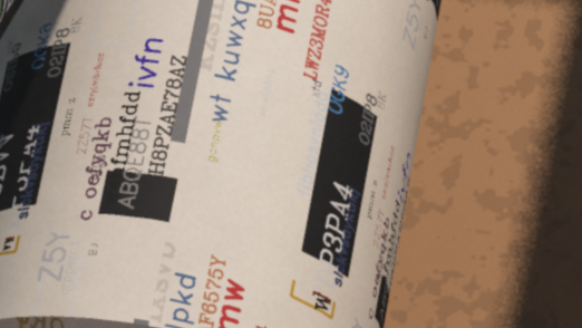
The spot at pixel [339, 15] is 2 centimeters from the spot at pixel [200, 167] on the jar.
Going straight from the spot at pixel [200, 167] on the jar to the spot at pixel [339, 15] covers 2 centimeters.
